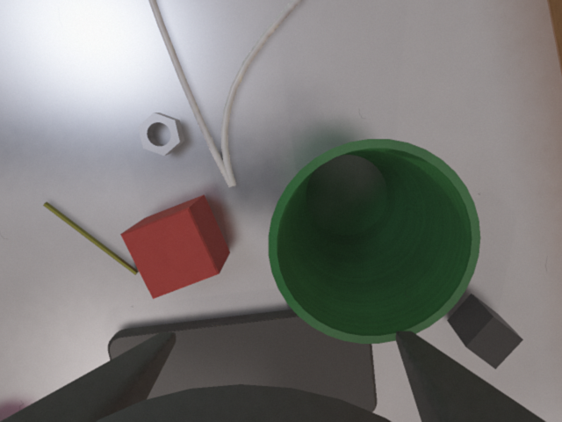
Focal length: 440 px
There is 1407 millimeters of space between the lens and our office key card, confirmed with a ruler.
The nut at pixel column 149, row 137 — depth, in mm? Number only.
236
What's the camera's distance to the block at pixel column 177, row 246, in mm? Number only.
218
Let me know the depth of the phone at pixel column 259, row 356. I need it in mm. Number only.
260
